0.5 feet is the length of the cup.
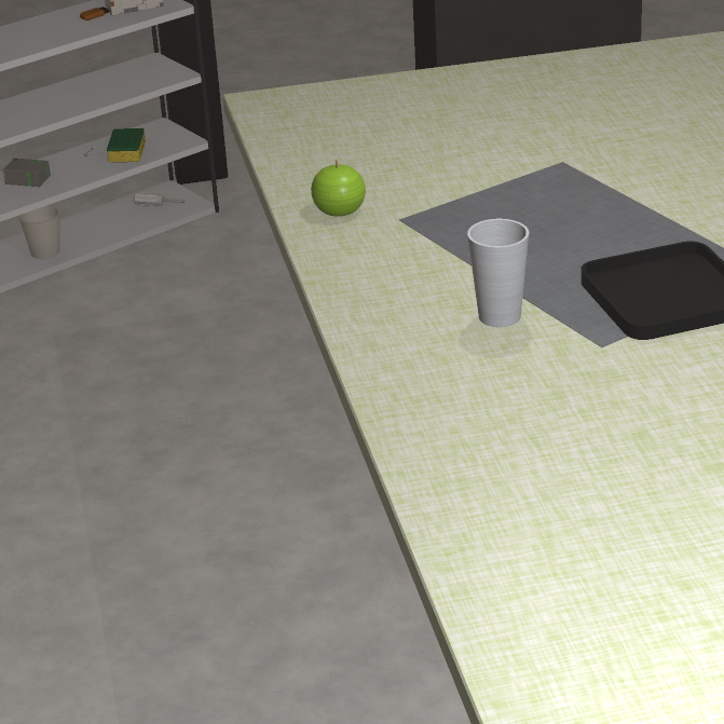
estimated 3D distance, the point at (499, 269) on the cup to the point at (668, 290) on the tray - 0.9 feet
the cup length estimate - 0.5 feet
